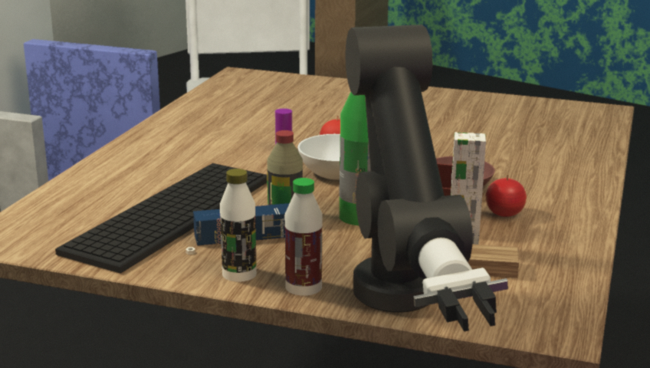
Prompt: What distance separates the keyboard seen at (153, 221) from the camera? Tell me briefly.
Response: The keyboard seen at (153, 221) is at a depth of 5 ft.

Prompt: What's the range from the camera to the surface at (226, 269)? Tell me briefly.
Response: In camera coordinates, the surface at (226, 269) has a depth of 5 ft.

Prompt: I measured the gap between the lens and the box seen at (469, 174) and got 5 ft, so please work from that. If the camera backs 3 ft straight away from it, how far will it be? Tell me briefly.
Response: That comes to 8 ft.

